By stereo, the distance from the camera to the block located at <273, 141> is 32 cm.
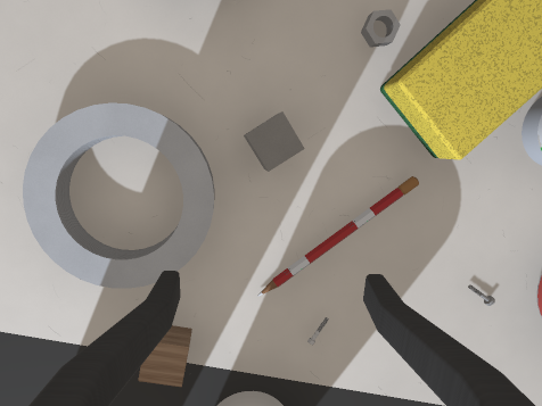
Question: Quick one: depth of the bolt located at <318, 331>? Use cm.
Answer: 37.7 cm

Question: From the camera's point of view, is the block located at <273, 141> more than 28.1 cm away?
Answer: yes

